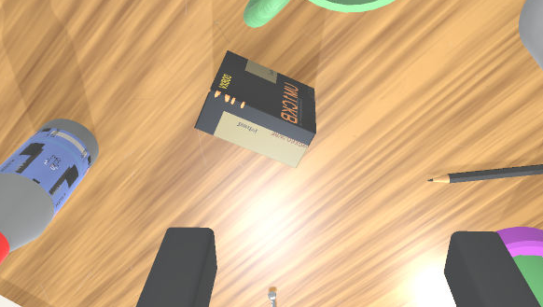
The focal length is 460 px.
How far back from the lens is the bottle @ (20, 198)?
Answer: about 27.8cm
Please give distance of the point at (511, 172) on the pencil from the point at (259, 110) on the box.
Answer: about 20.9cm
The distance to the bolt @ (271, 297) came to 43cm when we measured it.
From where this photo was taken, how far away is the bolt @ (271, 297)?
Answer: 43cm
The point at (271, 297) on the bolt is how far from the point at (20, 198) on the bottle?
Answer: about 23.7cm
